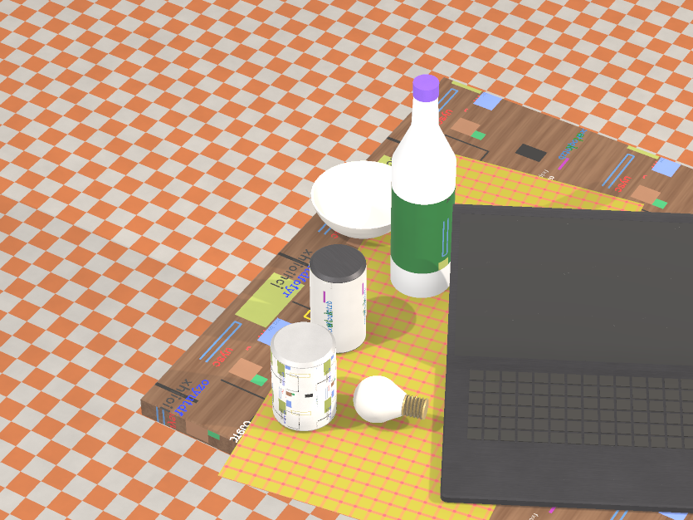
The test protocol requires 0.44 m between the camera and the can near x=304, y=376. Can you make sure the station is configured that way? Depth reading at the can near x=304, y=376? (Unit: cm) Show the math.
True span: about 12.5 cm
Endpoints: (302, 322), (304, 430)
Apparent span = sqrt((304 - 302)^2 + (430 - 322)^2) = 108 px
Focal length: about 2260 px
Distance = focal length * true span / apparent span = 2260 * 12.5 / 108 = 261.6 cm
